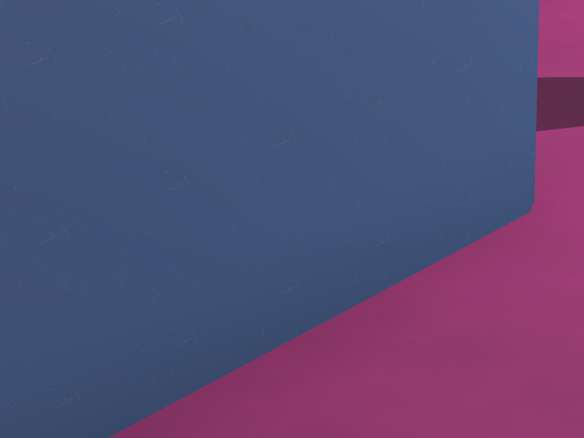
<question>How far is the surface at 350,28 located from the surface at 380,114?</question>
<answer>3.8 cm</answer>
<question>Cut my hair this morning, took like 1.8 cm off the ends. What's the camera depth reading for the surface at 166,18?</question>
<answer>55 cm</answer>
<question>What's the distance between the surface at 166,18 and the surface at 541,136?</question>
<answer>31.6 cm</answer>
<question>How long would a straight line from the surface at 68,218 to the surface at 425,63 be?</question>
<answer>17.6 cm</answer>
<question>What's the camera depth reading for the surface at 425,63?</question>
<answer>66 cm</answer>
